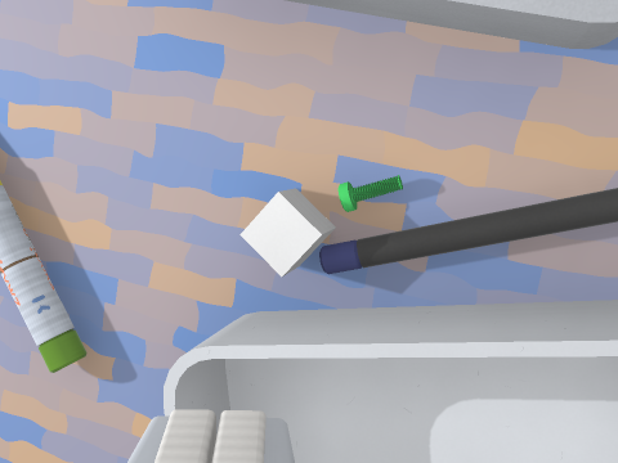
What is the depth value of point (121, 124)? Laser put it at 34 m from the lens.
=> About 0.227 m, going by the photo. Is 34 m a typo?
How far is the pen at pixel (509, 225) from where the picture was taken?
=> 0.186 m
